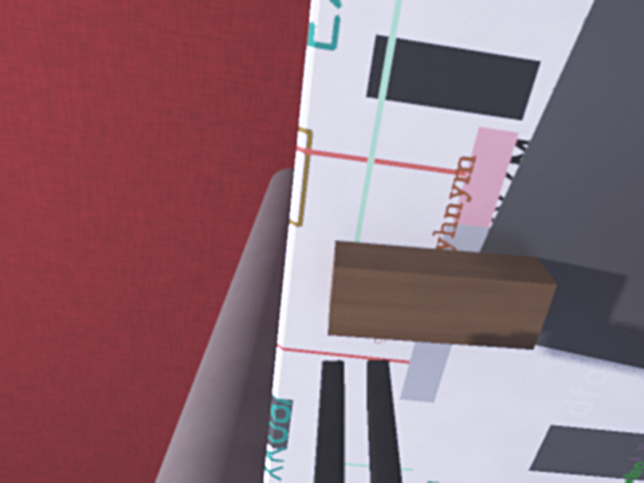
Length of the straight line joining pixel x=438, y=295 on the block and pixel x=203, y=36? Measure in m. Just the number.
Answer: 0.822
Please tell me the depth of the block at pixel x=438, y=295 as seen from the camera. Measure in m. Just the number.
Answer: 0.135
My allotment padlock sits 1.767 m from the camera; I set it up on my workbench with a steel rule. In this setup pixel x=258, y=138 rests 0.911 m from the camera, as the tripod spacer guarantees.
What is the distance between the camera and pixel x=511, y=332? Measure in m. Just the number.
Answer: 0.14
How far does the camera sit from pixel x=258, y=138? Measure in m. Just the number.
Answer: 0.911
